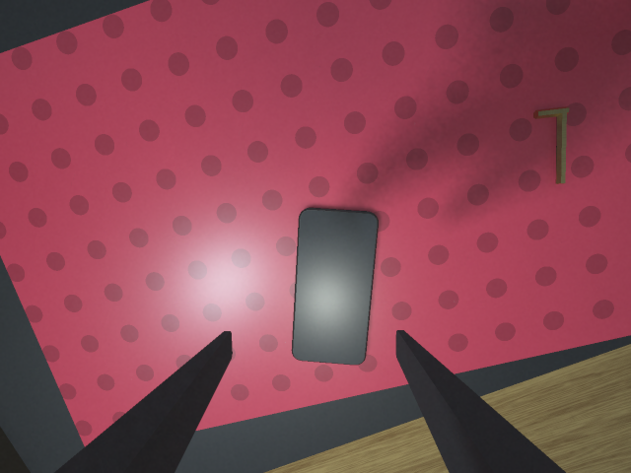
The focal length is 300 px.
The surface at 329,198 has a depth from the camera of 272 mm.
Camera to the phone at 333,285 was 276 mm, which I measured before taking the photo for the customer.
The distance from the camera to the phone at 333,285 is 276 mm.
